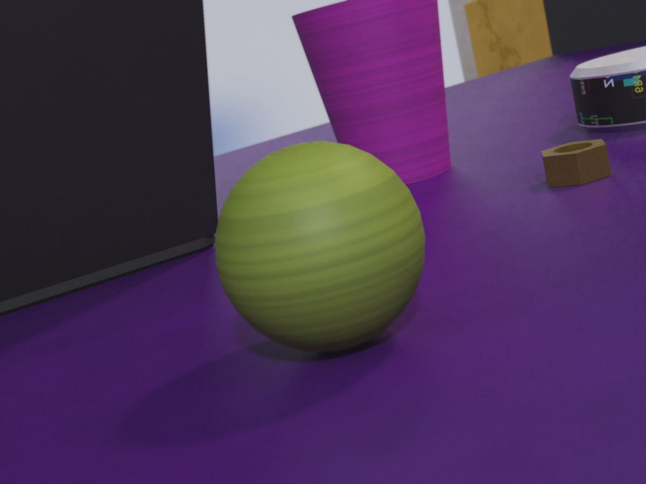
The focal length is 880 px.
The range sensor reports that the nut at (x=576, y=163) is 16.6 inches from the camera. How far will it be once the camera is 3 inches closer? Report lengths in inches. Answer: 13.6
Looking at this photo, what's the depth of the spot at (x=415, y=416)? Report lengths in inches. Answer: 8.7
